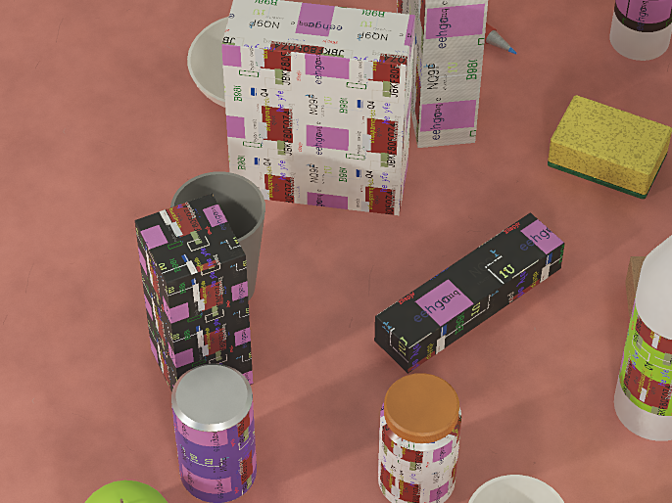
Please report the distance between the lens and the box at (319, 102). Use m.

1.76 m

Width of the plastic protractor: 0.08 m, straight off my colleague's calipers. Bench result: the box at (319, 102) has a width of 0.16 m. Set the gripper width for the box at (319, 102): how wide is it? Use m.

0.16 m

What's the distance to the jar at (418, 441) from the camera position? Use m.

1.54 m

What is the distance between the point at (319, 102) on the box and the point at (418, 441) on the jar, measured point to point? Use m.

0.33 m

